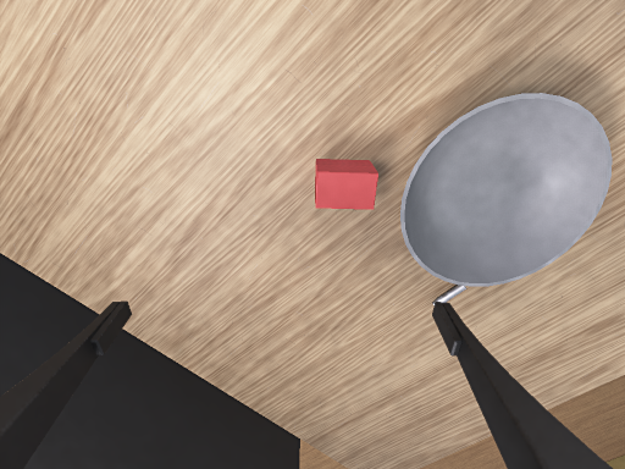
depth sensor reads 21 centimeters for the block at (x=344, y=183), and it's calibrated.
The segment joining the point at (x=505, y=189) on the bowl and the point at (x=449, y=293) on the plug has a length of 10 centimeters.
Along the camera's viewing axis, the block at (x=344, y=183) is 21 centimeters out.
